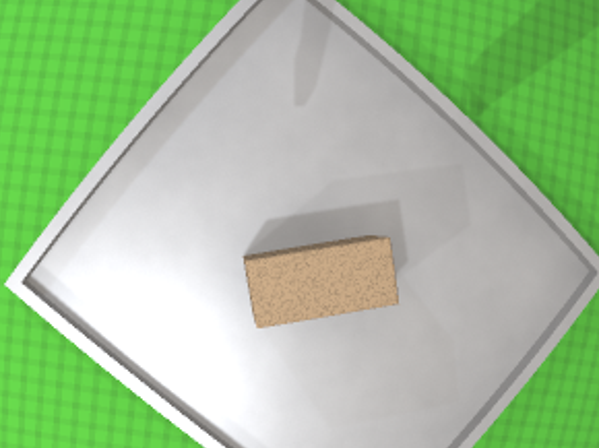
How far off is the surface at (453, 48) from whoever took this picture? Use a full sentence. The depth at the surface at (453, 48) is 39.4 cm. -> Relative to the camera, the surface at (453, 48) sits at a depth of 39.4 cm.
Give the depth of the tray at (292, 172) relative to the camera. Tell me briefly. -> The depth at the tray at (292, 172) is 37.8 cm.
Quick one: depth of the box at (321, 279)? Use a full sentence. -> The distance from the camera to the box at (321, 279) is 33 cm.
